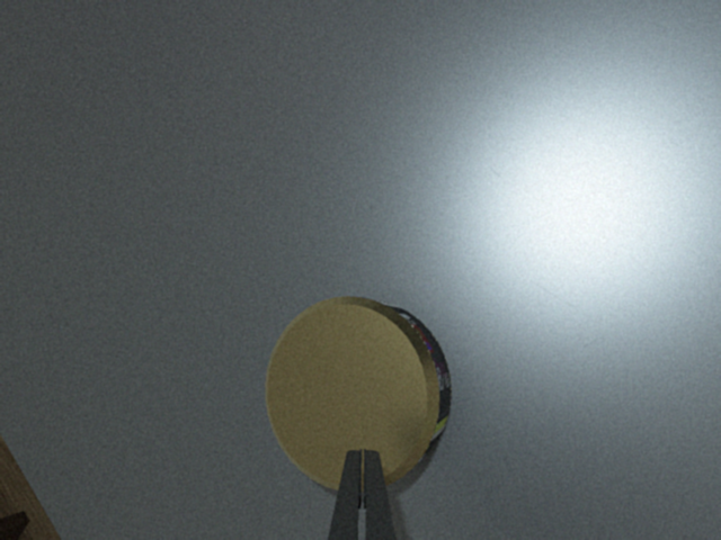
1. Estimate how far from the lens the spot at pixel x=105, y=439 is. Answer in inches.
11.3 inches
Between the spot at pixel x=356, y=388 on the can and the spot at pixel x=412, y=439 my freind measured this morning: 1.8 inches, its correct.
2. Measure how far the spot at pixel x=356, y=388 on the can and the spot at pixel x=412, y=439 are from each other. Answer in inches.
1.8 inches
